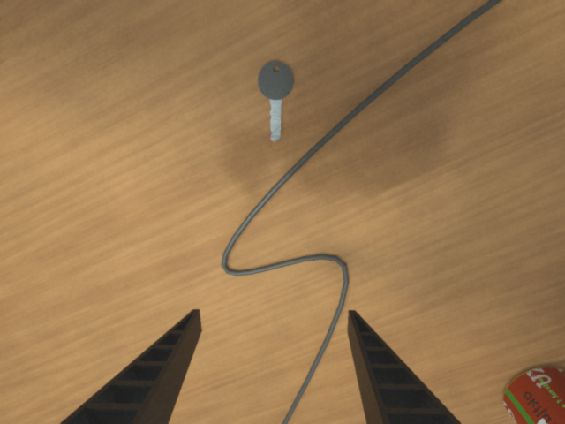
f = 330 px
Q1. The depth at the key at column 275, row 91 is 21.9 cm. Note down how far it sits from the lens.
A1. 21.9 cm.

